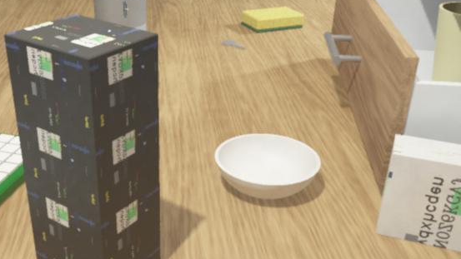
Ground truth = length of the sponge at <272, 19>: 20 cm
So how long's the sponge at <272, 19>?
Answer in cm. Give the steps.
Physical size ≈ 20.0 cm (as stated)
No estimate is needed, so the answer is 20.0 cm.
